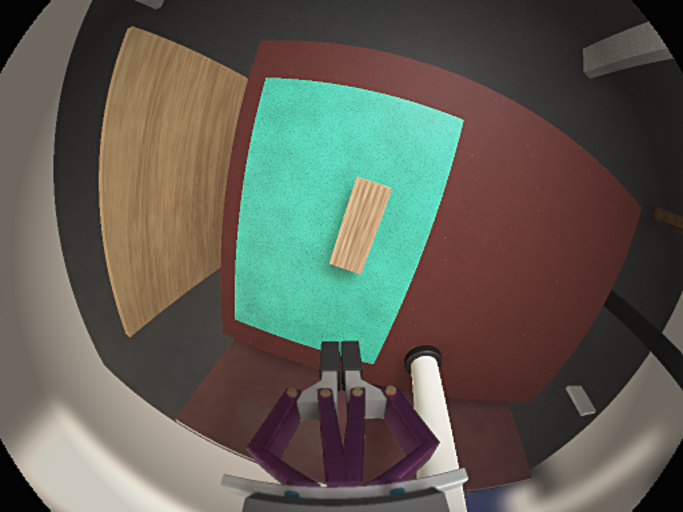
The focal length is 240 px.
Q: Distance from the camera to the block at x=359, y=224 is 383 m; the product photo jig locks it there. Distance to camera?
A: It looks closer to 383mm, so I'd double-check that 383 m.
